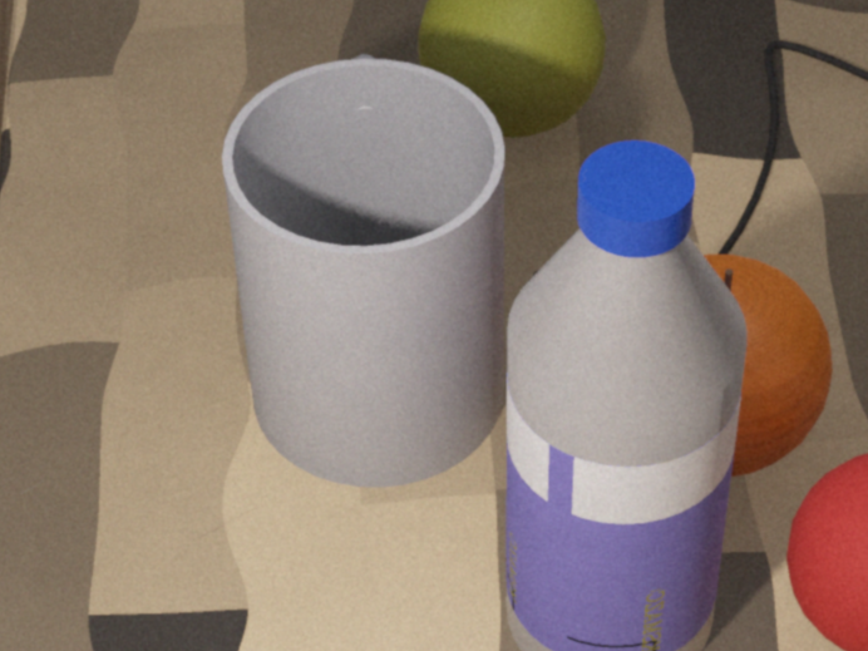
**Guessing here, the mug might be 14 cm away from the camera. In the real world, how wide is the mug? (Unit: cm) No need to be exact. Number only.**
8

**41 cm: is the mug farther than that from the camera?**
Yes.

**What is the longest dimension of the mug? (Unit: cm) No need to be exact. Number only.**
14

